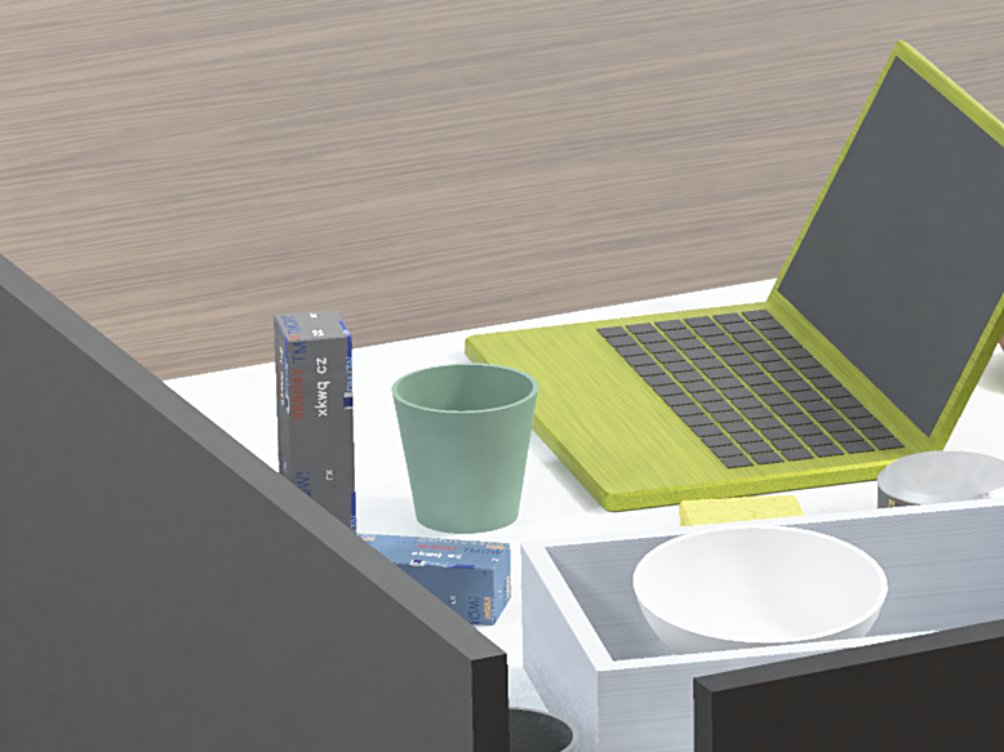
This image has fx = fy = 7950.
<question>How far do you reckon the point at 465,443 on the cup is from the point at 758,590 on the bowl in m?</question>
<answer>0.28 metres</answer>
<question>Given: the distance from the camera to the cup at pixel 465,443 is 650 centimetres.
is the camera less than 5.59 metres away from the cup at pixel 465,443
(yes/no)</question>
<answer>no</answer>
